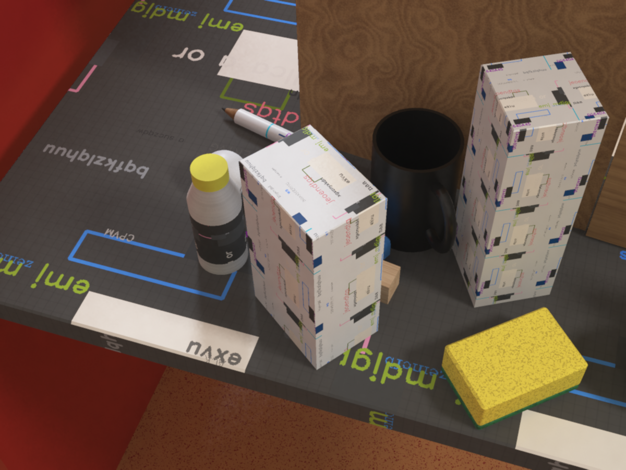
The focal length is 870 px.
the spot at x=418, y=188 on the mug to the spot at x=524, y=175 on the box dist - 4.5 inches
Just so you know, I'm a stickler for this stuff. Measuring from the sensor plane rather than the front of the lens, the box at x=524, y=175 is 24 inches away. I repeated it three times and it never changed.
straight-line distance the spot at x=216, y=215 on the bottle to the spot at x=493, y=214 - 8.6 inches
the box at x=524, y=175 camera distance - 24 inches
